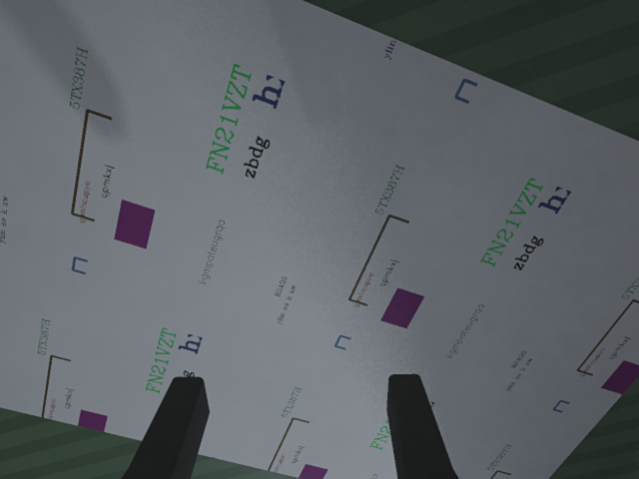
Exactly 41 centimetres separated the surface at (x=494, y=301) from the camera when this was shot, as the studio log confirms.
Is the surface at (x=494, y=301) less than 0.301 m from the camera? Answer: no
